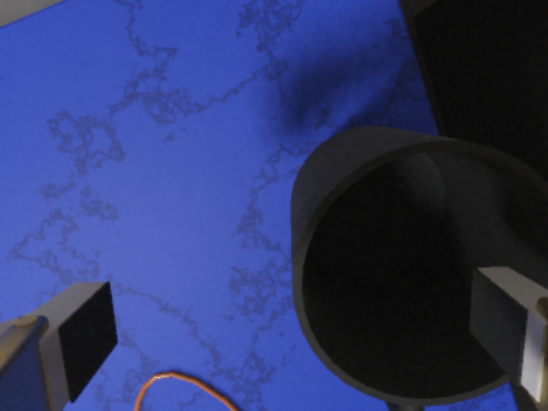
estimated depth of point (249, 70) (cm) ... 21
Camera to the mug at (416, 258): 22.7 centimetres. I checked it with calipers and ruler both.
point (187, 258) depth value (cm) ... 23.6
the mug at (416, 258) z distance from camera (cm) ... 22.7
